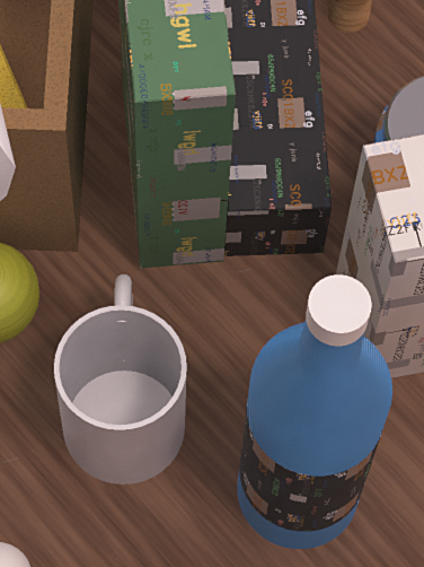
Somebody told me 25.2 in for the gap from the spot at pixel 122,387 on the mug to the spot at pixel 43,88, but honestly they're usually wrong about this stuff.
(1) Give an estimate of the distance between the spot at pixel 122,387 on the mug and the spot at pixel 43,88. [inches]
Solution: Approx. 8.9 in.
